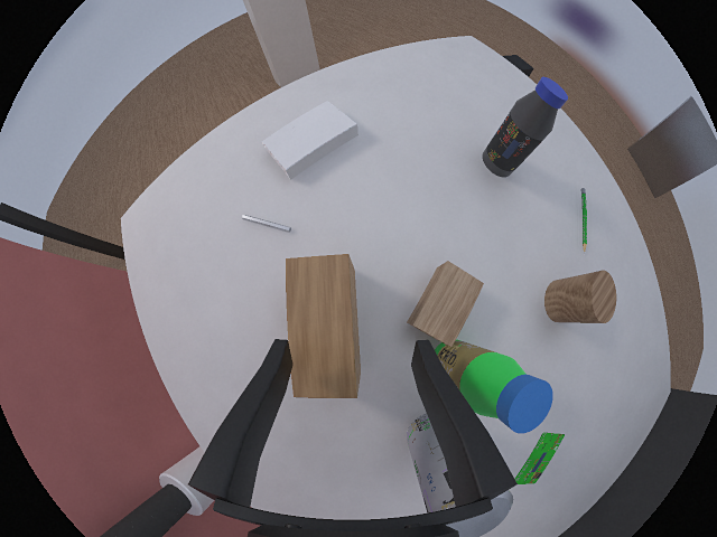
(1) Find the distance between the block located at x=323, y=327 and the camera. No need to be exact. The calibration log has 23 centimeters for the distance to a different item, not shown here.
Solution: About 15 centimeters
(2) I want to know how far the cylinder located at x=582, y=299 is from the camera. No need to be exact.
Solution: About 16 centimeters
